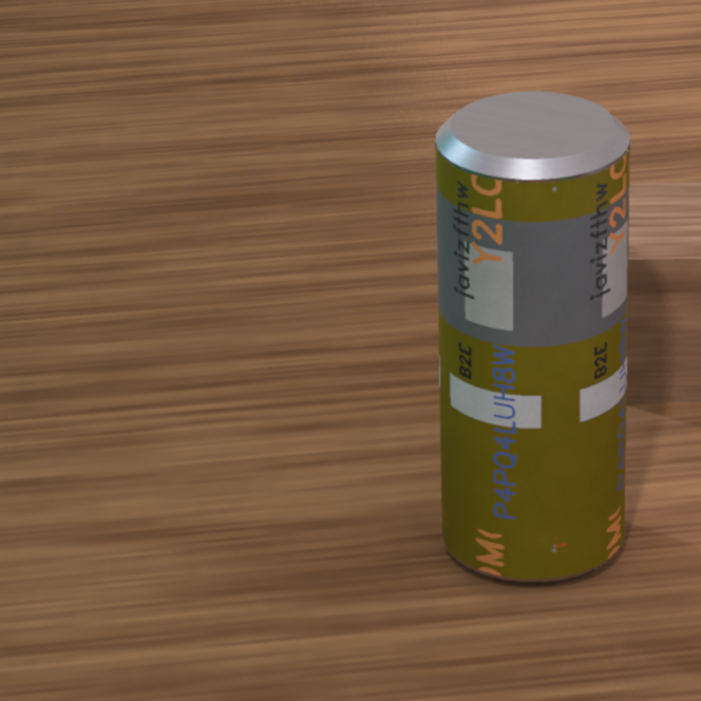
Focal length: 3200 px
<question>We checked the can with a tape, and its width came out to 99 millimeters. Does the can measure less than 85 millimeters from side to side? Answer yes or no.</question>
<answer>No</answer>
